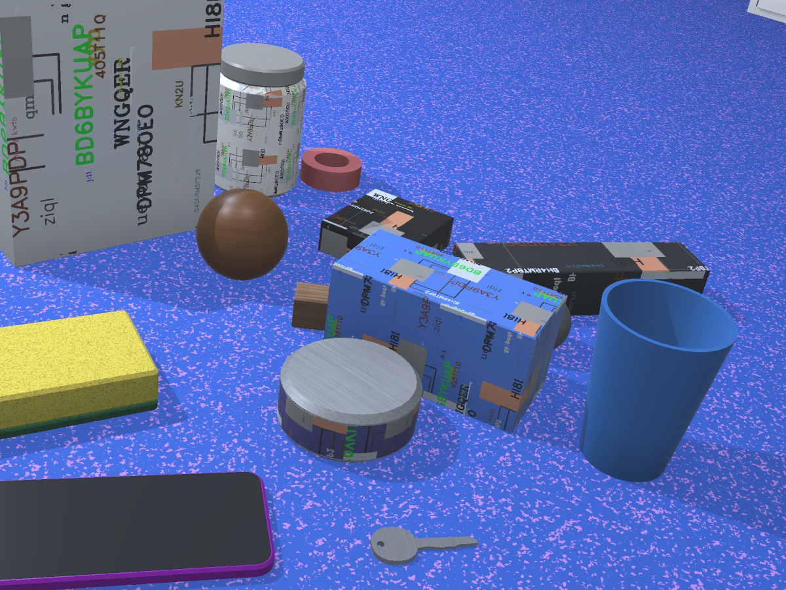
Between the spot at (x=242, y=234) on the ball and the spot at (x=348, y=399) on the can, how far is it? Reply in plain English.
A straight line from the spot at (x=348, y=399) on the can to the spot at (x=242, y=234) on the ball would be 178 mm long.
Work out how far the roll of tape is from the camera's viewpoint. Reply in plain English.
The camera is separated from the roll of tape by 871 mm.
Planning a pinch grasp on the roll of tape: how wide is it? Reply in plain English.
For the roll of tape, the width is 54 mm.
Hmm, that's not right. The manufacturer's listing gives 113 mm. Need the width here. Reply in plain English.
The width of the roll of tape is 113 mm.
